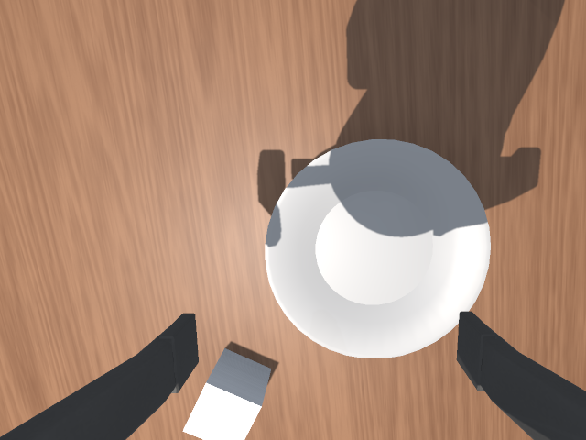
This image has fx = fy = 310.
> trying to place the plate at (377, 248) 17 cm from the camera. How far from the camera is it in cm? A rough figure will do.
roughly 21 cm
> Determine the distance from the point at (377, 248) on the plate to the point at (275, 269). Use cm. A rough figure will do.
roughly 7 cm
